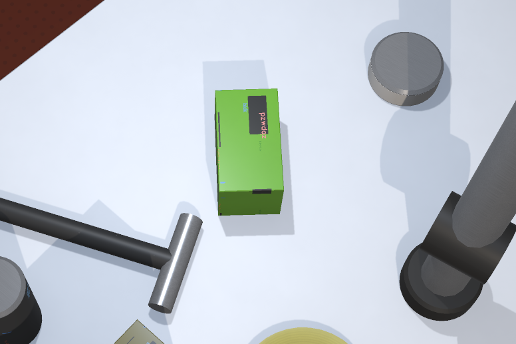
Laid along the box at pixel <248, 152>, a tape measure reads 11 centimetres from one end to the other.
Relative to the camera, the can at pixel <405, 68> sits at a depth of 96.8 centimetres.
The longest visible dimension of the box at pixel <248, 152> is 11 centimetres.
